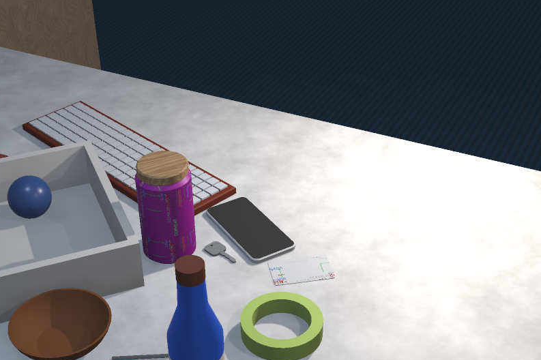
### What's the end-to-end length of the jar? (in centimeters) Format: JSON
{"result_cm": 16.2}

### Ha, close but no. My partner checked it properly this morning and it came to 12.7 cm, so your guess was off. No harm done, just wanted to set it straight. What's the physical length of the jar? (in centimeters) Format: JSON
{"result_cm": 12.7}

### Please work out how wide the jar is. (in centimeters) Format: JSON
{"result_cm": 5.9}

